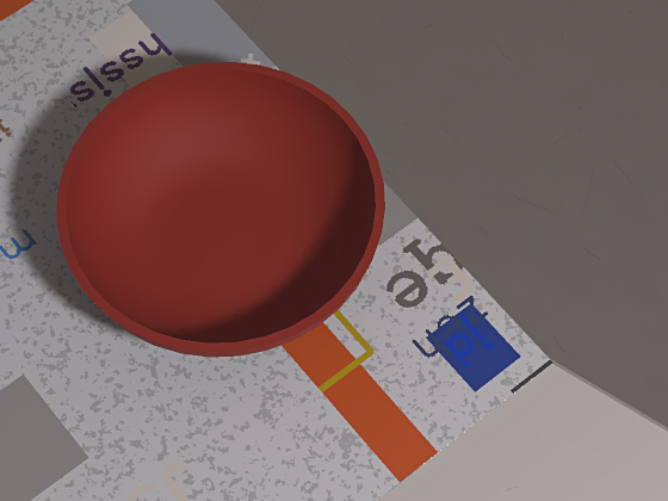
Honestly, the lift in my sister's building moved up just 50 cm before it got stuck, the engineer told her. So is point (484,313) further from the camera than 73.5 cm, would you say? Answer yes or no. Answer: no
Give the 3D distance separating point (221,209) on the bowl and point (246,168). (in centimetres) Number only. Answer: 1.7
